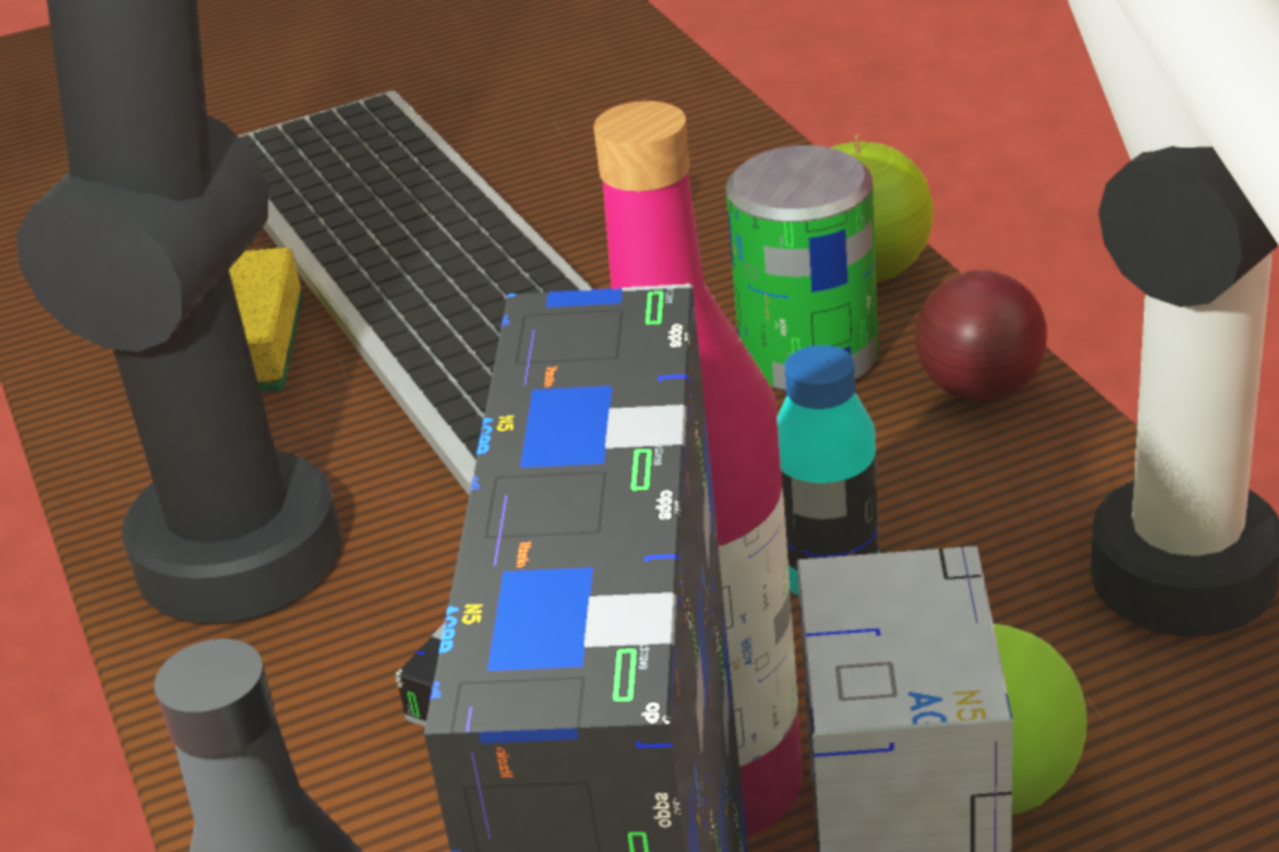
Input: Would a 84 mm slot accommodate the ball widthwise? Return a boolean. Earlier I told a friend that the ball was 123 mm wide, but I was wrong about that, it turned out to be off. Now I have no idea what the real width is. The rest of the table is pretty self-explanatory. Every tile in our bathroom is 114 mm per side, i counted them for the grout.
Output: true
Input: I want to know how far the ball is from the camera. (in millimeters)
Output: 997 mm
